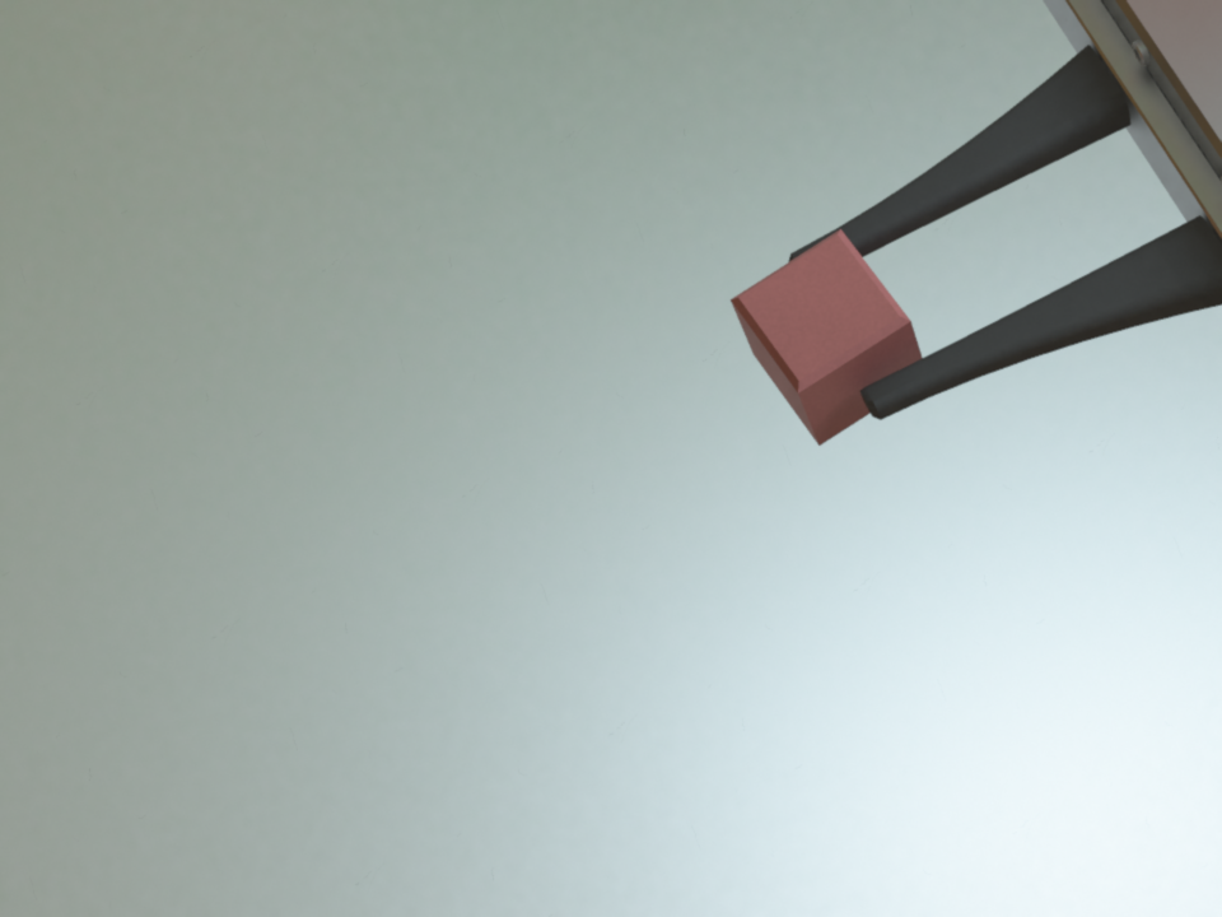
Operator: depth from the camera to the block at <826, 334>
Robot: 52.4 cm
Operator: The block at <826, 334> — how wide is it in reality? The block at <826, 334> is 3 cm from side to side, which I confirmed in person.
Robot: 3 cm
